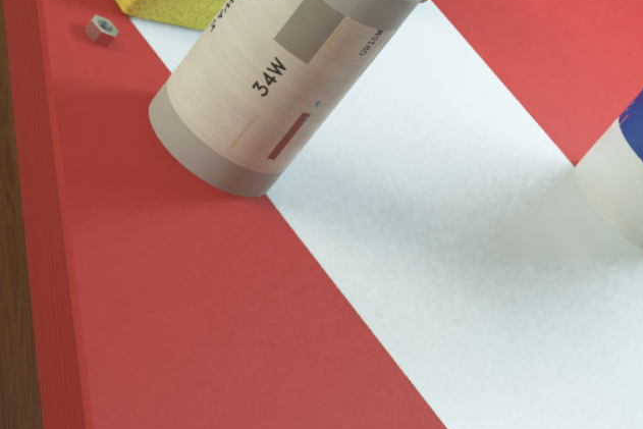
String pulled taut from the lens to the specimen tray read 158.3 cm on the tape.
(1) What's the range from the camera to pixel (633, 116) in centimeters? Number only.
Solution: 118.7
